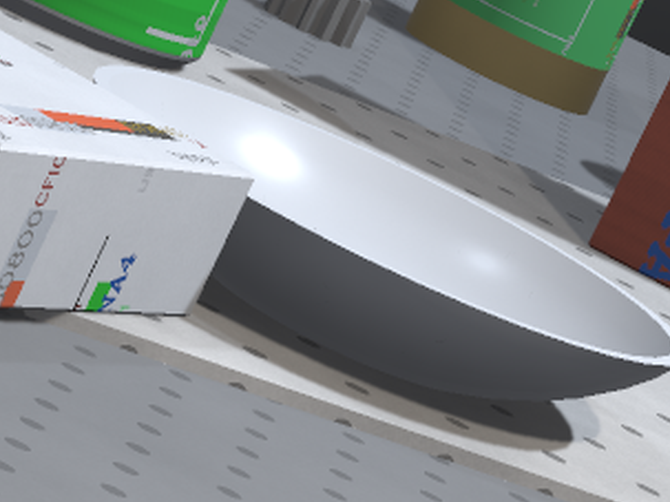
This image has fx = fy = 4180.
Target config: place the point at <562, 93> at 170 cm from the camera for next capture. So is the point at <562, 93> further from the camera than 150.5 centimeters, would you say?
No.
